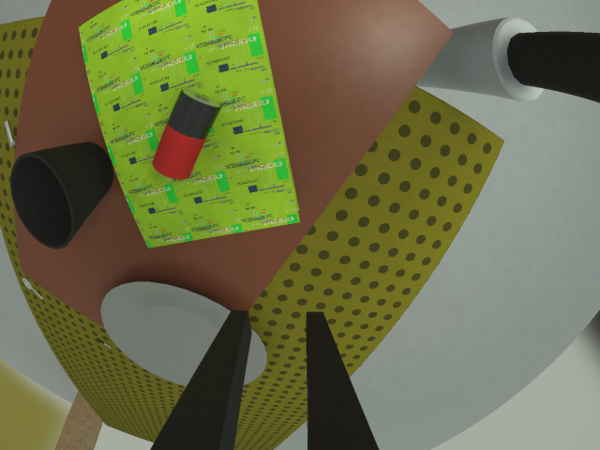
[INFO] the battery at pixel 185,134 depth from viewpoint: 16.8 centimeters
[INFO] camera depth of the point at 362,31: 18.3 centimeters
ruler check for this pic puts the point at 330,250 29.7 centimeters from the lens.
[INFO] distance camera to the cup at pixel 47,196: 19.7 centimeters
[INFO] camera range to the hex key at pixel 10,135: 19.4 centimeters
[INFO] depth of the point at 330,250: 29.7 centimeters
